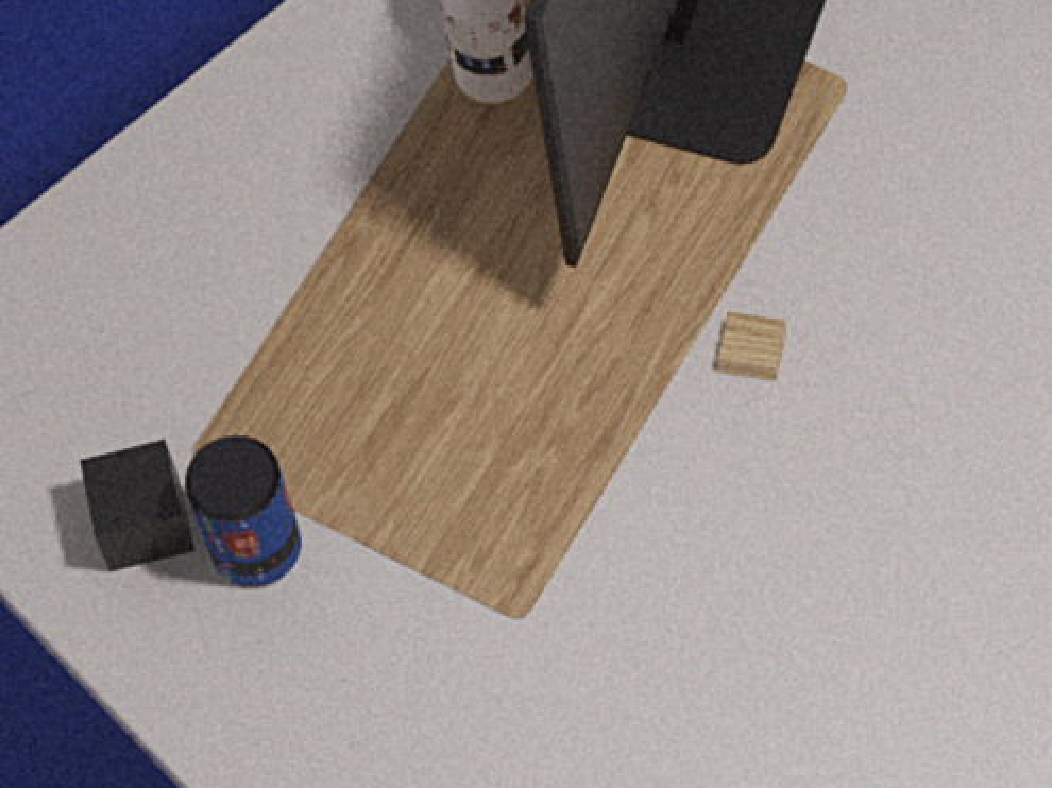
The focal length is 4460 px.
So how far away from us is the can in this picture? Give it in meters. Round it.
3.1 m

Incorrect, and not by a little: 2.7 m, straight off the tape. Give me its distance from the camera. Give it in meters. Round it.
2.7 m

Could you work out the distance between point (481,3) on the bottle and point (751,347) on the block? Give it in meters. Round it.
0.3 m

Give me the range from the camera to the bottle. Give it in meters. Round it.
2.8 m

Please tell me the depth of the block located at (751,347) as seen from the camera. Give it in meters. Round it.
2.8 m

